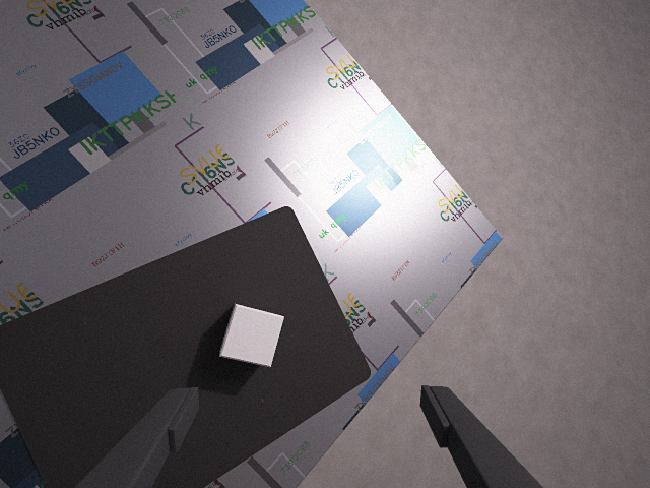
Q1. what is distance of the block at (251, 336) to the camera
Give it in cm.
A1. 30.6 cm

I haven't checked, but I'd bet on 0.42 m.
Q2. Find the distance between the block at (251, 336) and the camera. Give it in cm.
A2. 30.6 cm

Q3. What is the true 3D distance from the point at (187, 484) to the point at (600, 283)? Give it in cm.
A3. 178.1 cm

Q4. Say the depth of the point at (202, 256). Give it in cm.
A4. 34.9 cm

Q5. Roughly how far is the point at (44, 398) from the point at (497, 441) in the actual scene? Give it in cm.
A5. 36.7 cm

